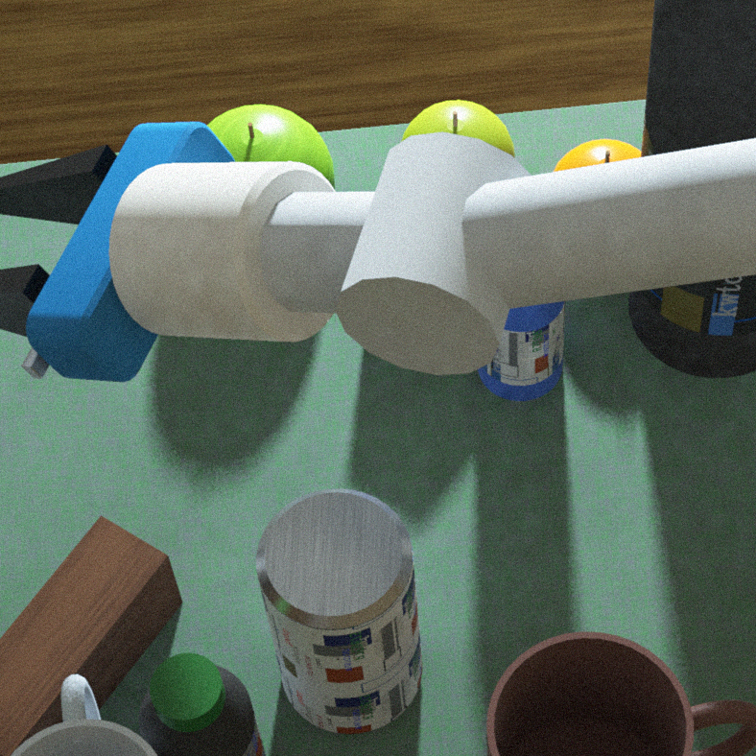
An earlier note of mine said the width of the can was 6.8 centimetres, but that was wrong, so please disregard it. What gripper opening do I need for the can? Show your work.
Depth ≈ 86.3 cm
Edges: (269, 628), (415, 594)
Span in pixels = √((415 − 269)² + (628 − 594)²) = 150 px
Focal length ≈ 2040 px
Real span = depth × span in pixels / focal length = 86.3 × 150 / 2040 = 6.3 cm
